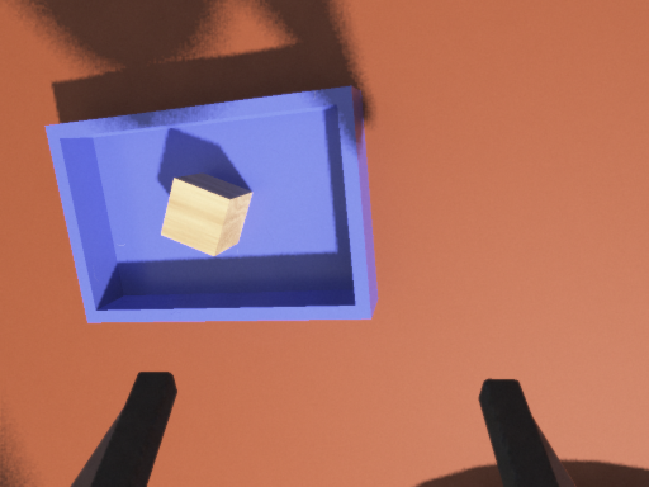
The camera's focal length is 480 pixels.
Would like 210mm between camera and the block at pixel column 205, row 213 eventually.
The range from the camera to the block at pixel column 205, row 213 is 171mm.
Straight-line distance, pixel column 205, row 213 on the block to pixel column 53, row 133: 69mm.
